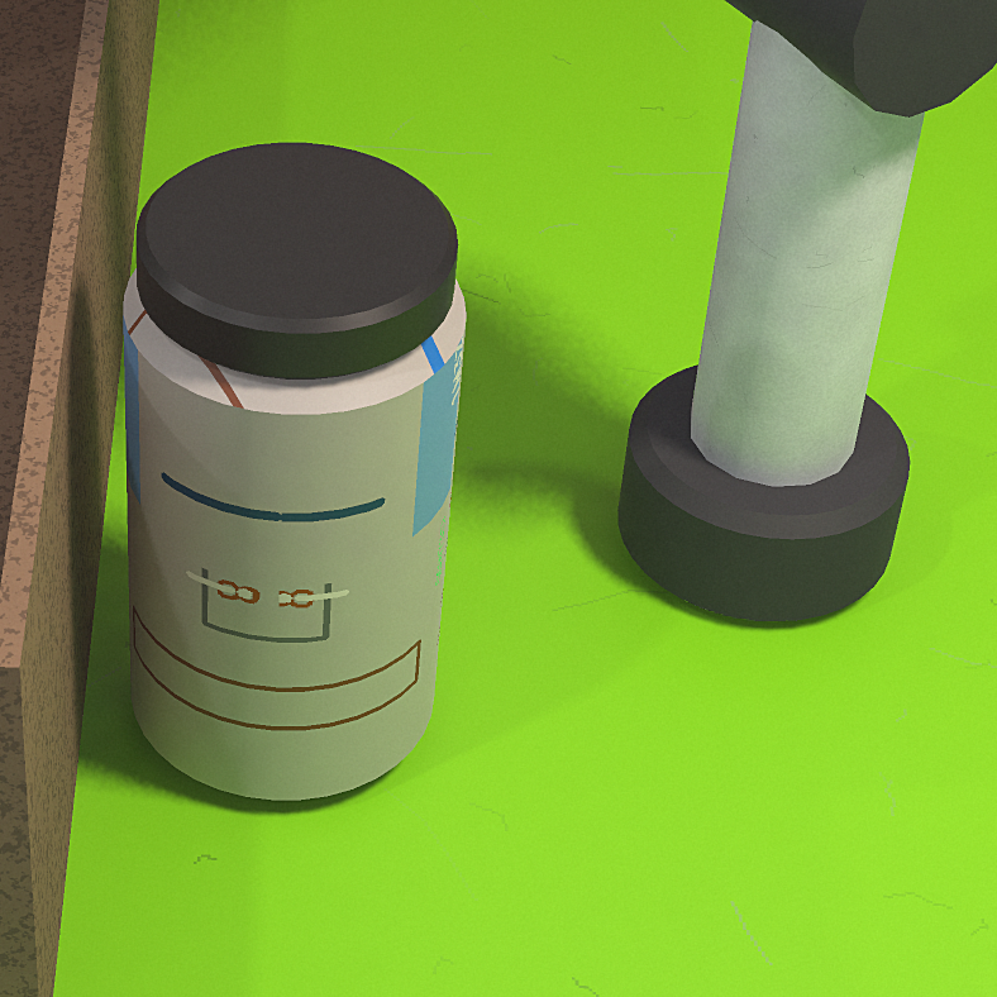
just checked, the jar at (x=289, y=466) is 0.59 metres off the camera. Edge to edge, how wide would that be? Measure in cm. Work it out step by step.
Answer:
Depth ≈ 59.0 cm (as stated)
Edges: (127, 471), (452, 471)
Span in pixels = 452 - 127 = 325 px
Focal length ≈ 2710 px
True span = depth * span in pixels / focal length = 59.0 * 325 / 2710 = 7.1 cm
